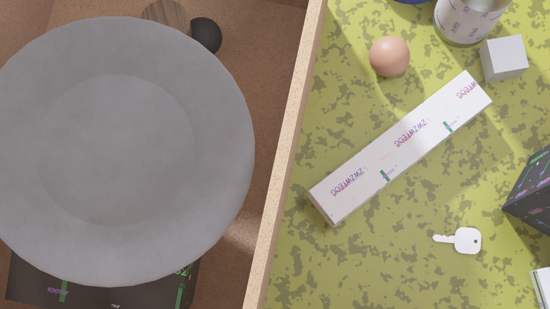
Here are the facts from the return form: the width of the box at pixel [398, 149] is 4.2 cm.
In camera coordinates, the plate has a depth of 66.4 cm.
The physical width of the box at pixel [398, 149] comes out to 4.2 cm.
